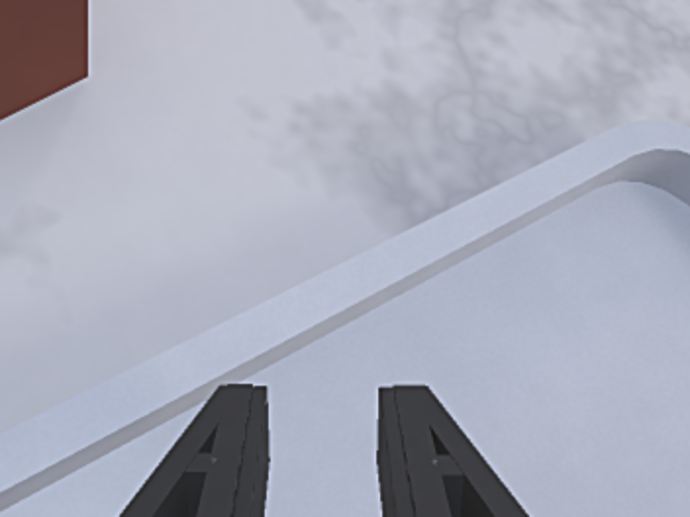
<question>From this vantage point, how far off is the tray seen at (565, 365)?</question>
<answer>15.5 cm</answer>
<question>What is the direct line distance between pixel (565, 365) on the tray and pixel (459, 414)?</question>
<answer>2.7 cm</answer>
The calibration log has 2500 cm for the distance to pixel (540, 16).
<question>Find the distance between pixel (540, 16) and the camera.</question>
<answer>About 20.6 cm, going by the photo. Is 2500 cm a typo?</answer>
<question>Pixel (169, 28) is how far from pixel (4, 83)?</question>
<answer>4.3 cm</answer>
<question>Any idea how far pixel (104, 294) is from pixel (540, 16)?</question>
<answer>13.7 cm</answer>
